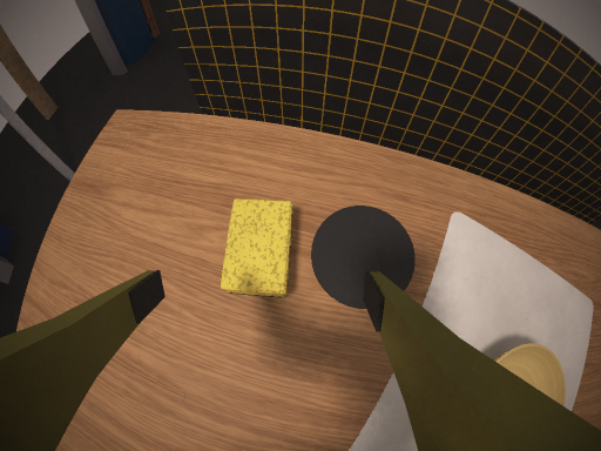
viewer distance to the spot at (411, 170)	296 mm
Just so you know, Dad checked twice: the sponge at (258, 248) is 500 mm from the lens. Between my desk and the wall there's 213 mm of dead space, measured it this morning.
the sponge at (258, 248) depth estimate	500 mm
